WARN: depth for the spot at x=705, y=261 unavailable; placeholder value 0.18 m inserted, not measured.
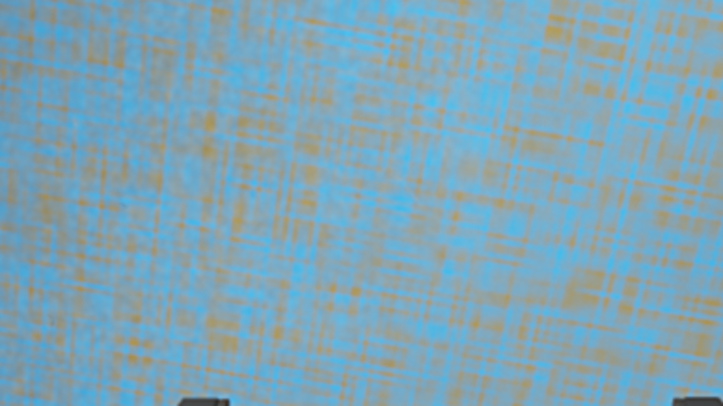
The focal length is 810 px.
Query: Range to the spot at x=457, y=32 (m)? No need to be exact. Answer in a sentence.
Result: Seen from the camera, the spot at x=457, y=32 lies at a depth of 0.16 m.
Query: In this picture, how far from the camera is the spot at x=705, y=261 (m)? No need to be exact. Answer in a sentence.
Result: The camera is separated from the spot at x=705, y=261 by 0.17 m.
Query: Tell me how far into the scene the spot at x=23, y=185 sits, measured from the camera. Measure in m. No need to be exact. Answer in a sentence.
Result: In camera coordinates, the spot at x=23, y=185 has a depth of 0.18 m.
